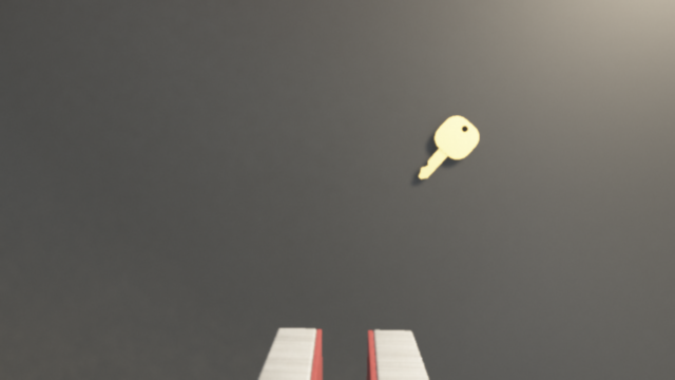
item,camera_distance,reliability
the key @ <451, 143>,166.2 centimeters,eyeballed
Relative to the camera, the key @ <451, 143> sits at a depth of 25.7 centimeters.
